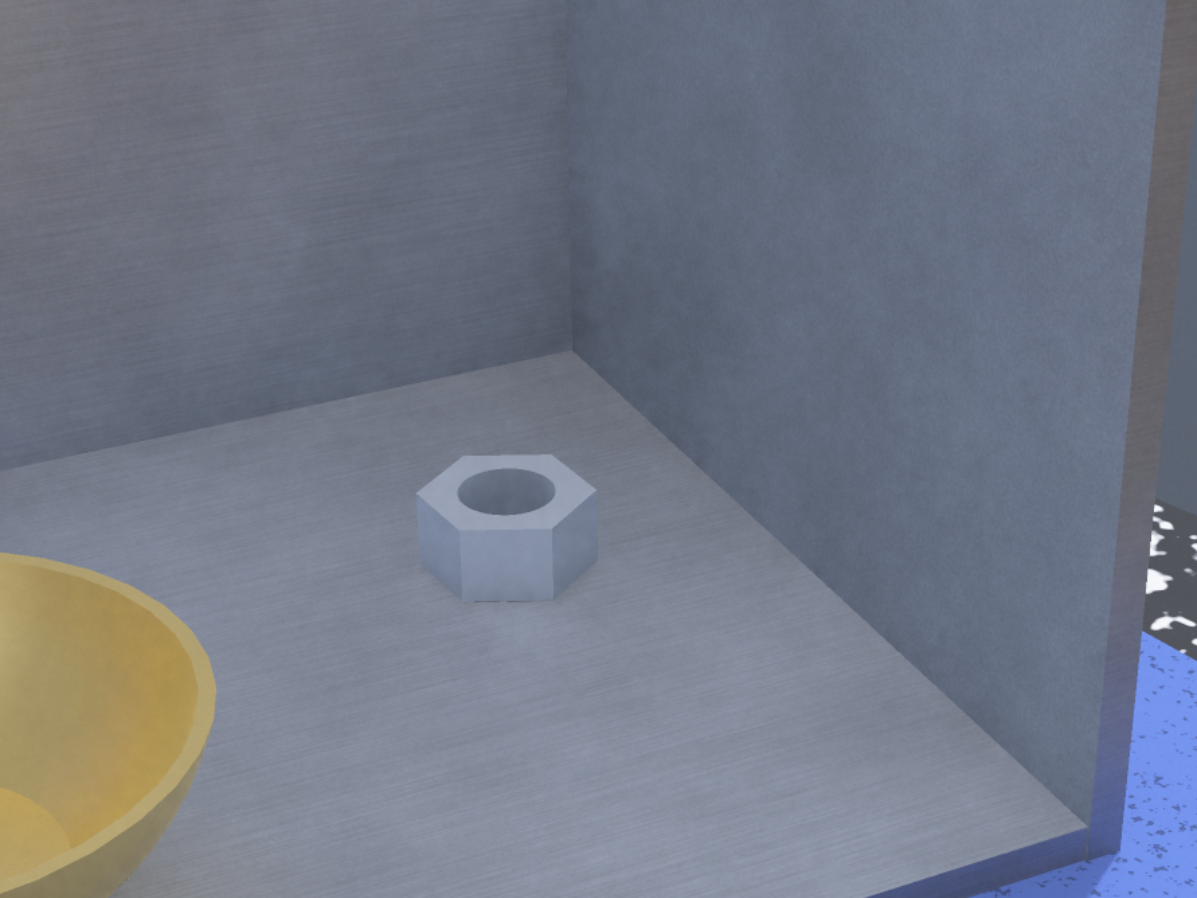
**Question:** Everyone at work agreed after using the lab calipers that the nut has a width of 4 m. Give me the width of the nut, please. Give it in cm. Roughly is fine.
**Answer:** About 4 cm, going by the photo. Is 4 m a typo?

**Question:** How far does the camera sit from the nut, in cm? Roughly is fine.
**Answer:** 56 cm

